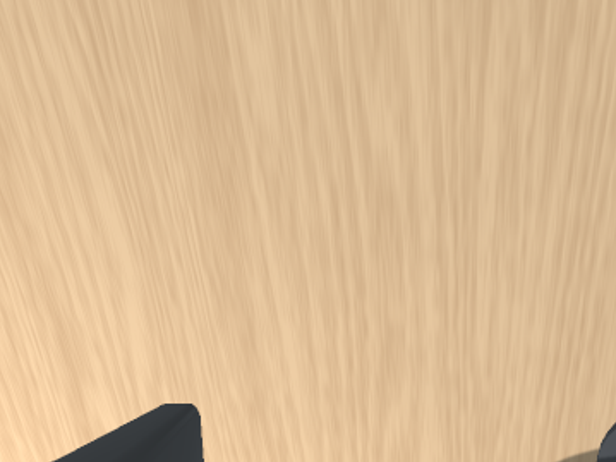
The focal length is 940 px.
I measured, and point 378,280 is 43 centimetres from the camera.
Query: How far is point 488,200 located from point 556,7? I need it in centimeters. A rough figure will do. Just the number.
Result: 9
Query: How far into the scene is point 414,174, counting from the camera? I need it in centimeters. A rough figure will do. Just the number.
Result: 39
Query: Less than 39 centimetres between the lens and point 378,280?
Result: No
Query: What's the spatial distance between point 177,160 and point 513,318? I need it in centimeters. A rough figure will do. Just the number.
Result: 17
